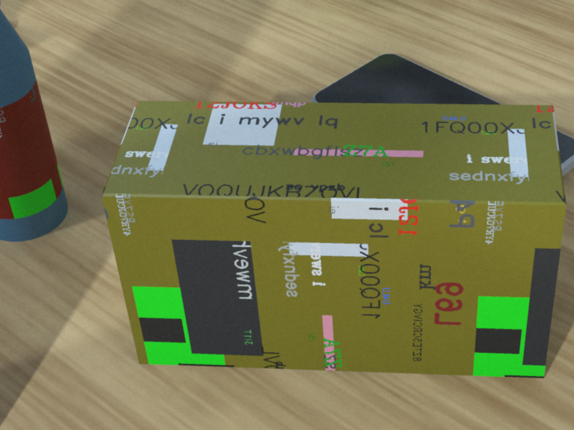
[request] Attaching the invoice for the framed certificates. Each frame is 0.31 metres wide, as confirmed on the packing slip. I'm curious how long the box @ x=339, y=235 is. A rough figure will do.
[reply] 0.17 metres
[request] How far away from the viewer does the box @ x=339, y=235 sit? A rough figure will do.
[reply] 0.42 metres
